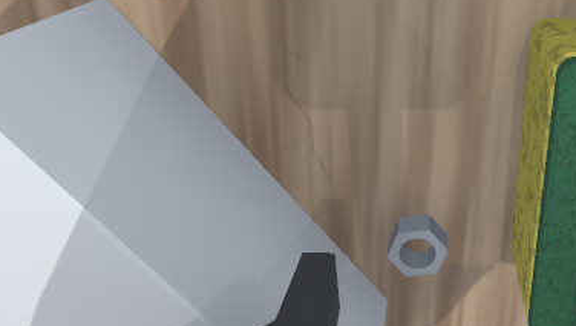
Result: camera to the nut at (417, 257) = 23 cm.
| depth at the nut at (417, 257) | 23 cm |
